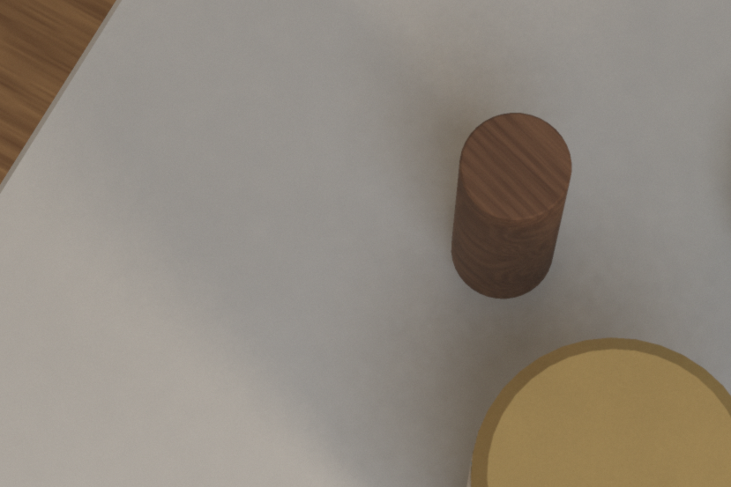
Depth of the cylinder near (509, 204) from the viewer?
83.1 centimetres
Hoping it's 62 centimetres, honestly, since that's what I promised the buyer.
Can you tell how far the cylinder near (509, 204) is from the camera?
83.1 centimetres
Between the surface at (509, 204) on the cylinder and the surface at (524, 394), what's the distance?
6.1 centimetres
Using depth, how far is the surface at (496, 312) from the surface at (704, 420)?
13.2 centimetres
